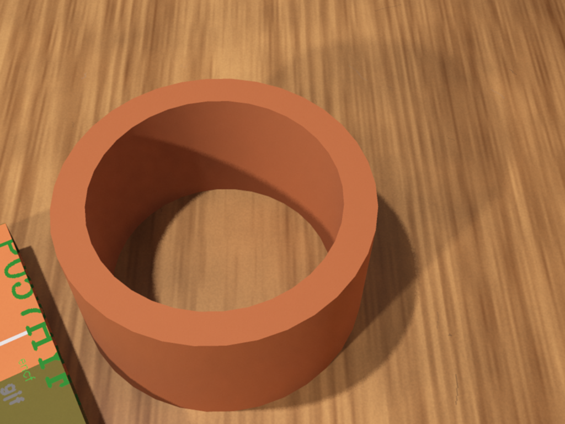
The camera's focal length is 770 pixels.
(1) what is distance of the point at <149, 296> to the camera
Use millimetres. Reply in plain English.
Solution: In camera coordinates, the point at <149, 296> has a depth of 262 millimeters.
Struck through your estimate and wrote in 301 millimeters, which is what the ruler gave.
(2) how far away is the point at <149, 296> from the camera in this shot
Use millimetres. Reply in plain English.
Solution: The distance from the camera to the point at <149, 296> is 301 millimeters.
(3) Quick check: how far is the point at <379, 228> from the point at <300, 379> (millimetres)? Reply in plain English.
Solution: The distance from the point at <379, 228> to the point at <300, 379> is 79 millimeters.
